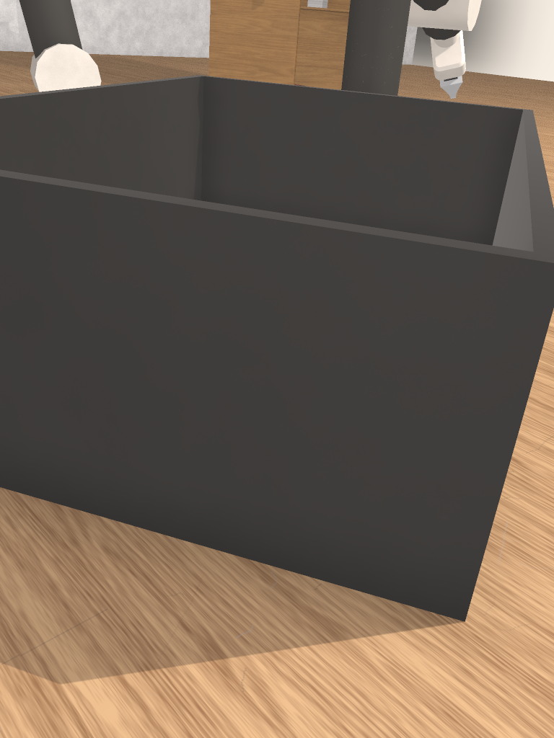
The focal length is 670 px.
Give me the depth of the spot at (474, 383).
Roughly 255 millimetres.
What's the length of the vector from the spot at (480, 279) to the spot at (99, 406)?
Straight line: 183 millimetres.
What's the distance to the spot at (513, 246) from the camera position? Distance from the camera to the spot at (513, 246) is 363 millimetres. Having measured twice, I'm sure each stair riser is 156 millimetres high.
It's 363 millimetres away.
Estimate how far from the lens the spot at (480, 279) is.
The camera is 237 millimetres from the spot at (480, 279).
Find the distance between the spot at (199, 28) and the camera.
4160 millimetres from the camera.
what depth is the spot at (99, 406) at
The camera is 318 millimetres from the spot at (99, 406).
